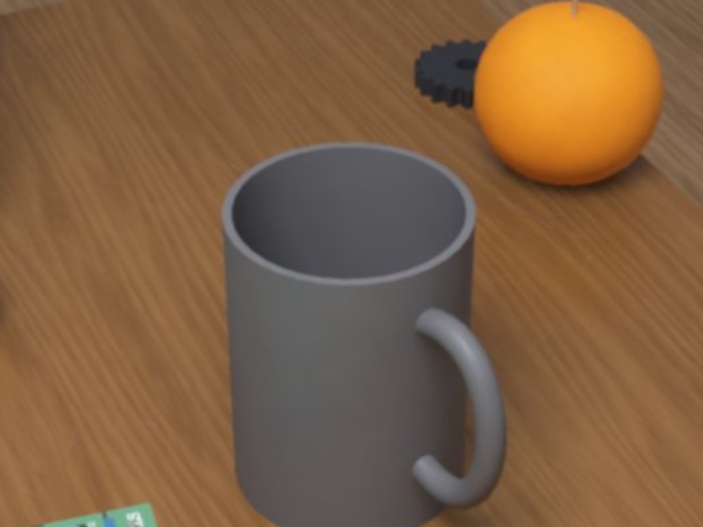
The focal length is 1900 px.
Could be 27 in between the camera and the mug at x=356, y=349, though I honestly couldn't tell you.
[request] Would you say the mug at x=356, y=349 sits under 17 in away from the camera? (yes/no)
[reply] No.
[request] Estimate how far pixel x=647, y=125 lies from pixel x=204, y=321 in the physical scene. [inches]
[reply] 8 in.
